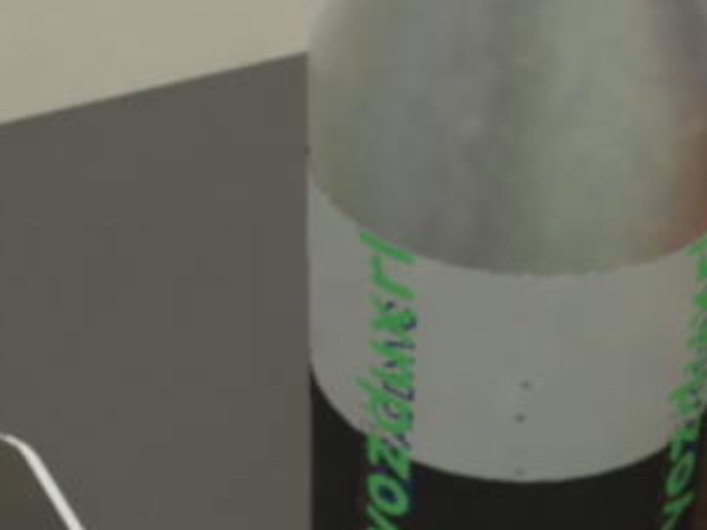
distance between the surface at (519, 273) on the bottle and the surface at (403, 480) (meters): 0.039
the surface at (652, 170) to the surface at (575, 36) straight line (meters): 0.019
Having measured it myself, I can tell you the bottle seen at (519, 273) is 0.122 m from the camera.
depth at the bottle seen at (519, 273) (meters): 0.122
